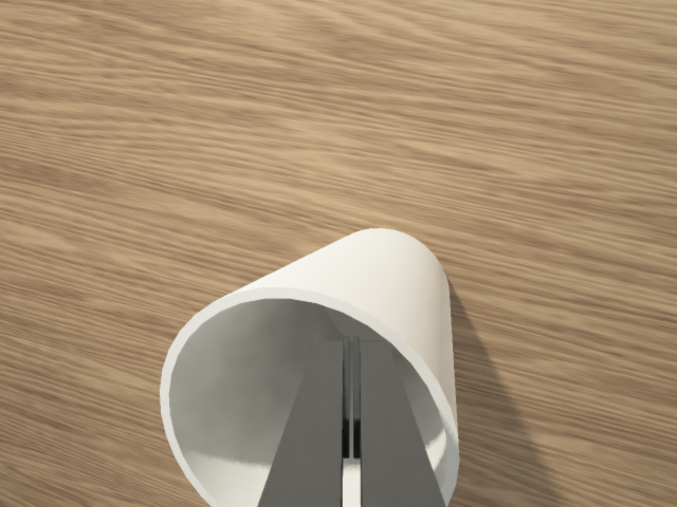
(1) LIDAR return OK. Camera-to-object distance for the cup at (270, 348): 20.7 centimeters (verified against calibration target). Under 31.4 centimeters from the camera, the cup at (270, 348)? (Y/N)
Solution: Y
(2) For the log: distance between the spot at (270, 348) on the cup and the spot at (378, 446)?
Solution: 11.2 centimeters
